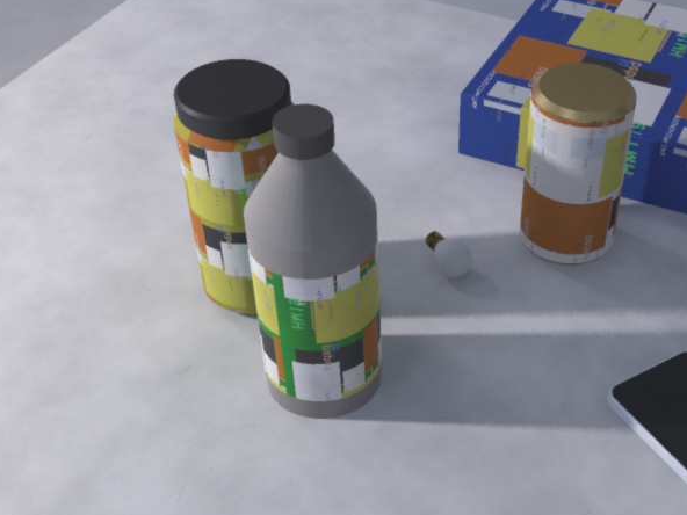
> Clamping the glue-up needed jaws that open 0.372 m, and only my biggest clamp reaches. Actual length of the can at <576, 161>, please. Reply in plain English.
I'd say 0.131 m.
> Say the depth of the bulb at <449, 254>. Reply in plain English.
It's roughly 0.709 m from the lens.
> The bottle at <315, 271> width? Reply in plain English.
The bottle at <315, 271>: about 0.066 m.
